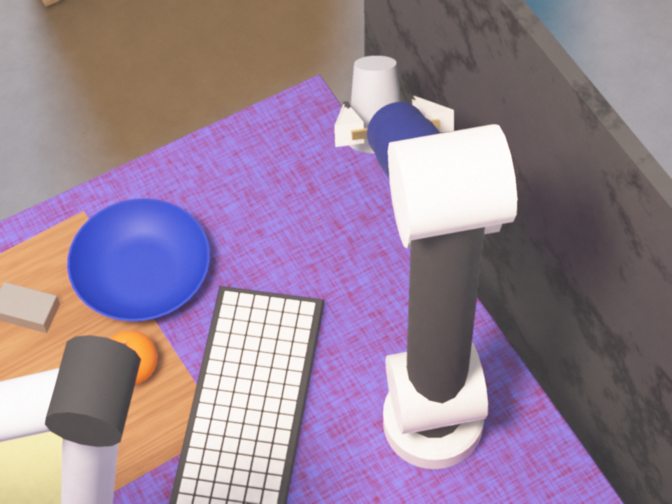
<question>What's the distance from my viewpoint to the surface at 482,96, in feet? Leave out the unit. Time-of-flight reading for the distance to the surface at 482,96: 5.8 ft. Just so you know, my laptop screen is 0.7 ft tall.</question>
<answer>5.8</answer>
